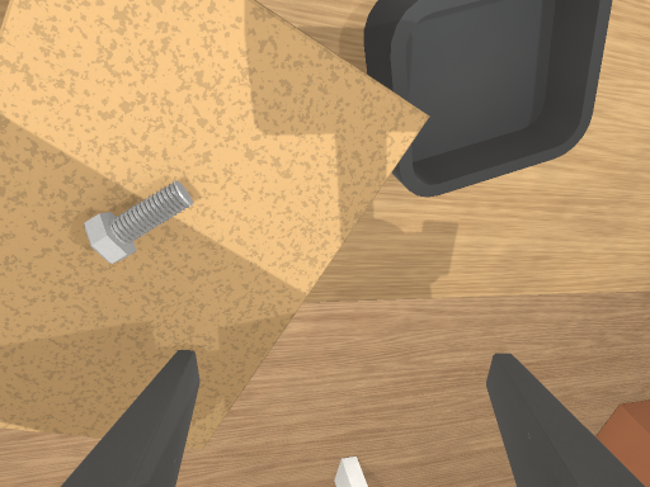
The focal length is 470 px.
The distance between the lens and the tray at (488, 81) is 24.3 centimetres.
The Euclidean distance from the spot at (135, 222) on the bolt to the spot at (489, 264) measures 25.8 centimetres.
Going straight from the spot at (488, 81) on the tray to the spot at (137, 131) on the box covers 18.9 centimetres.
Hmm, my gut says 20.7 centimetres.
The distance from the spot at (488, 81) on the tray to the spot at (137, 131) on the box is 18.9 centimetres.
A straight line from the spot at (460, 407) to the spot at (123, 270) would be 164.1 centimetres long.
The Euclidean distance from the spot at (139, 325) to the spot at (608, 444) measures 235.7 centimetres.
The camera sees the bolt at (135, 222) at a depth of 12.2 centimetres.
